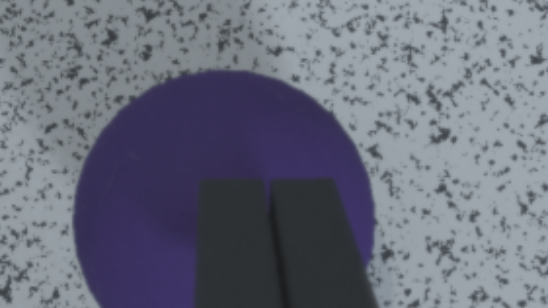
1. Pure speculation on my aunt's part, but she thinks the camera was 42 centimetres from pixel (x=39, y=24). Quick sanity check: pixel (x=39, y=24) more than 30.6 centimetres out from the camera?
No
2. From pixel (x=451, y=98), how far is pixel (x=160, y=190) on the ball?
6.1 centimetres
